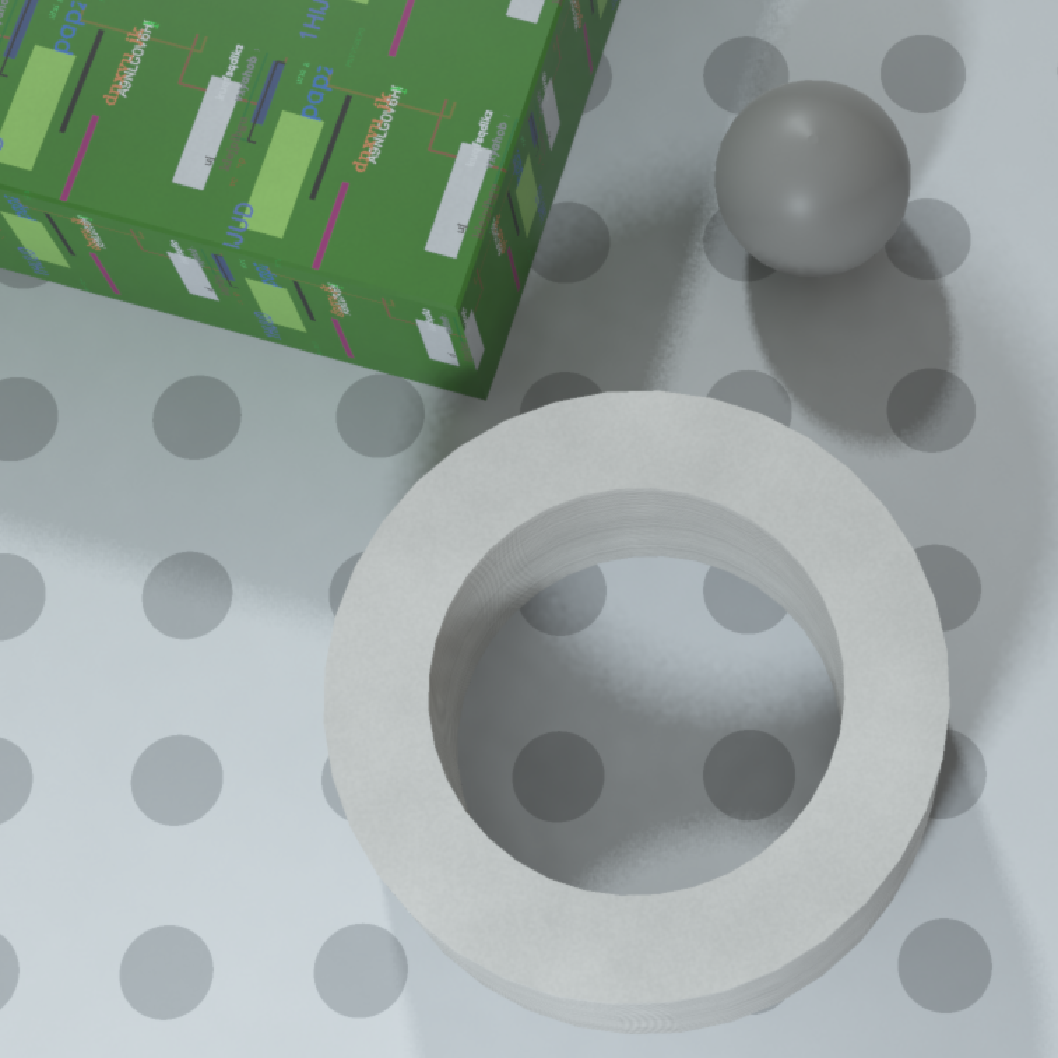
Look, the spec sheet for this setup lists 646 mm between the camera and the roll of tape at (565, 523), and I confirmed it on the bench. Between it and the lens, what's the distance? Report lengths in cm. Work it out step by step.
Distance from the camera = 64.6 cm, as given
So the depth is 64.6 cm.
